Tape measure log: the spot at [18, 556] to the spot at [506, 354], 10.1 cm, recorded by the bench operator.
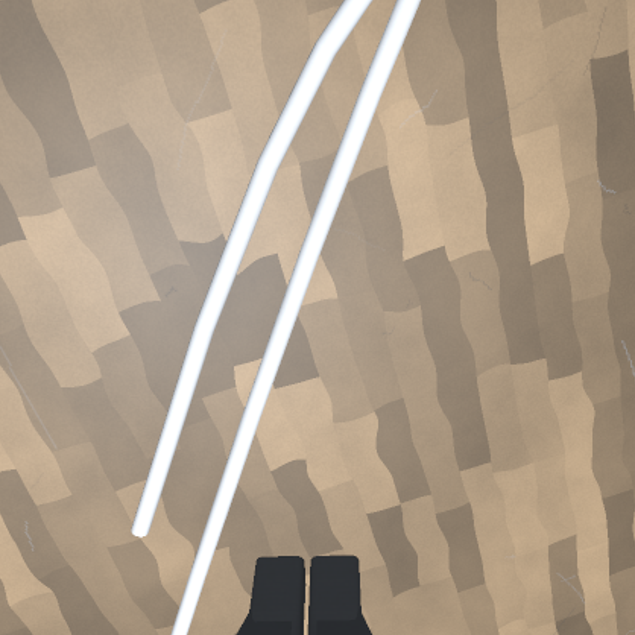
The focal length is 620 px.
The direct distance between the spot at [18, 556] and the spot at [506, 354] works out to 10.1 cm.
